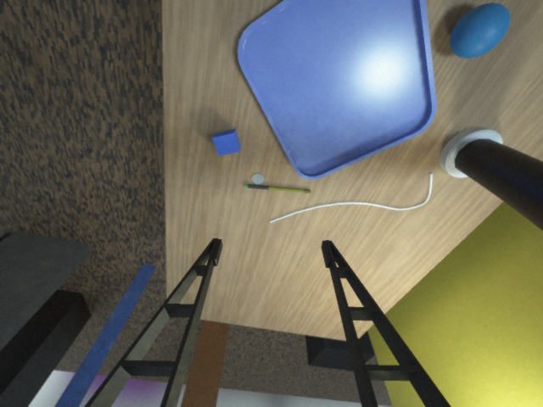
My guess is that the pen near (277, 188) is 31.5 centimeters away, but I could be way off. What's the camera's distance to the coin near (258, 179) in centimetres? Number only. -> 44.1
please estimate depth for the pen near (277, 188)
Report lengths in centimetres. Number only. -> 44.6
